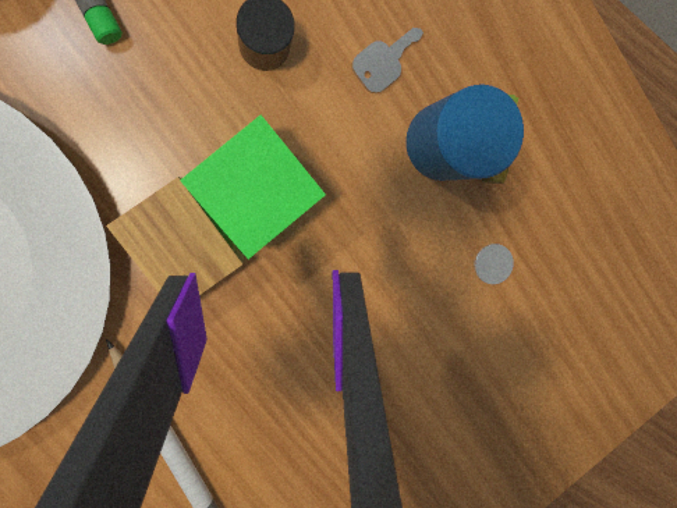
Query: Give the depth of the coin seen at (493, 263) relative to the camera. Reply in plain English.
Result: About 25.7 cm.
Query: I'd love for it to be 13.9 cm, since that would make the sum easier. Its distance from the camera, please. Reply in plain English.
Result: The camera is 25.7 cm from the coin seen at (493, 263).
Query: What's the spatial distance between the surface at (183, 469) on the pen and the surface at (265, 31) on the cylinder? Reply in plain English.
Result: Estimated: 22.9 cm.
